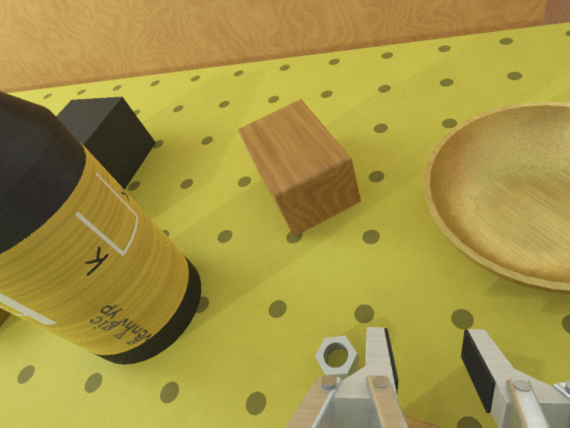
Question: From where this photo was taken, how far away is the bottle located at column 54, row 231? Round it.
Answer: 0.14 meters

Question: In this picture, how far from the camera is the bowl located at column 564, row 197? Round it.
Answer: 0.18 meters

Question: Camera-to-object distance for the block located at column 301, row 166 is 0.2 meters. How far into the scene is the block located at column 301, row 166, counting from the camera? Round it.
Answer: 0.2 meters

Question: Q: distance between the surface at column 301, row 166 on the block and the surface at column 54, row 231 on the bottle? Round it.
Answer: 0.11 meters

